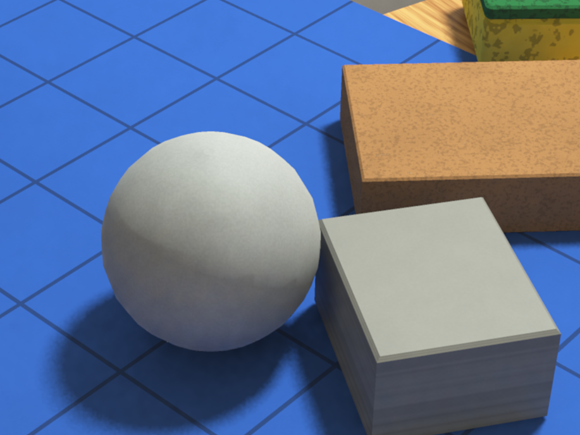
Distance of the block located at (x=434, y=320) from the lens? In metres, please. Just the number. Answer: 0.425
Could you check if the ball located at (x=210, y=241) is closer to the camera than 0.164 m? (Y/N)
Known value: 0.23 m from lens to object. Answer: N.
